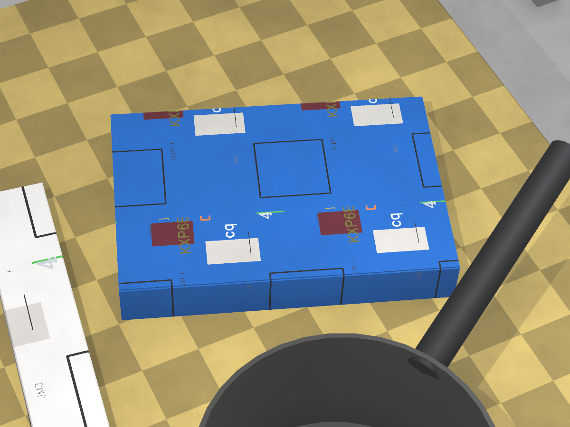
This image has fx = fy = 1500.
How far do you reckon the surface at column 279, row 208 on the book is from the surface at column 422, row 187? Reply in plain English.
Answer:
Roughly 3.9 inches in a straight line.
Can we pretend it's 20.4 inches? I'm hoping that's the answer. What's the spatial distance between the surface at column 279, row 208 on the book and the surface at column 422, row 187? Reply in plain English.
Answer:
Just about 3.9 inches.
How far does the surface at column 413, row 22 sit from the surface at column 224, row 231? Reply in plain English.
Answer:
About 10.7 inches, straight-line.
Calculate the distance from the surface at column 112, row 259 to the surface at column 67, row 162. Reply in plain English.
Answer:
It comes to 3.6 inches.
